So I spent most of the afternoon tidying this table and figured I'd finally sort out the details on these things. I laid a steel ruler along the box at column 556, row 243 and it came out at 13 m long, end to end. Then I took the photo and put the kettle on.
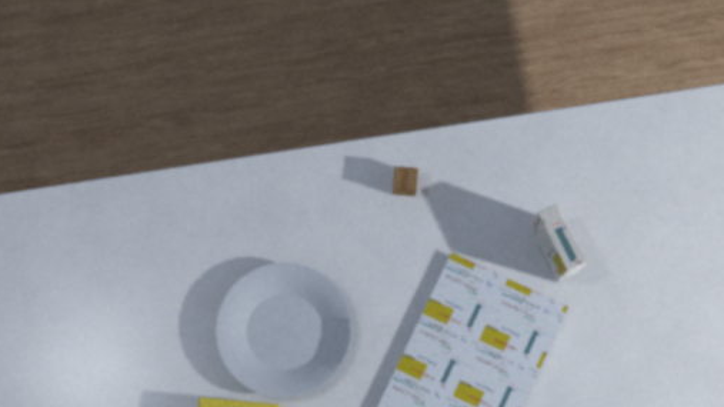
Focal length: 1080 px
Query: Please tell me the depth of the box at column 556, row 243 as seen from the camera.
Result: 1.35 m, roughly.
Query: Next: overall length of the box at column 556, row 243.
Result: It looks closer to 0.09 m, so I'd double-check that 13 m.
